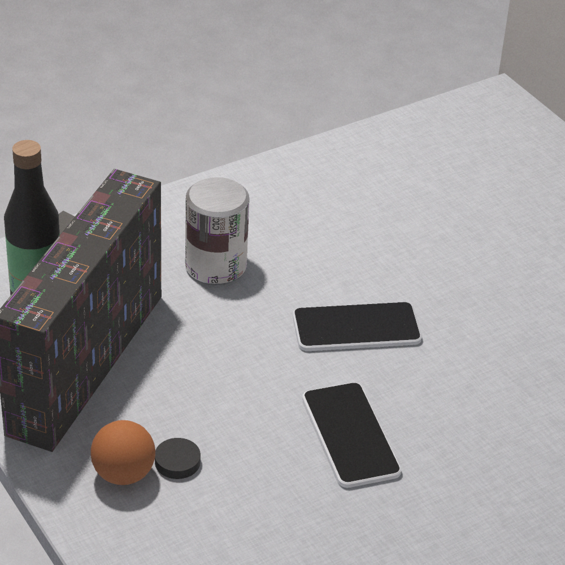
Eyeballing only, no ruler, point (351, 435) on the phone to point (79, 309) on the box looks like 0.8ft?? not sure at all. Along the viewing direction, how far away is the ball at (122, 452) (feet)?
5.5ft
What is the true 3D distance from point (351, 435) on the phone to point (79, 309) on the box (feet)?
1.1ft
